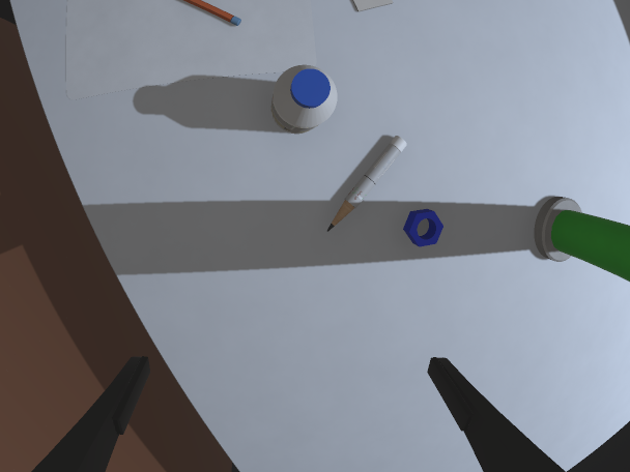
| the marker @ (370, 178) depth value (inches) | 15.9 |
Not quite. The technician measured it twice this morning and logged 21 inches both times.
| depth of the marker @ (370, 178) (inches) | 21 |
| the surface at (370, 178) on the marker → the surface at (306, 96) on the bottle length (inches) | 7.9 |
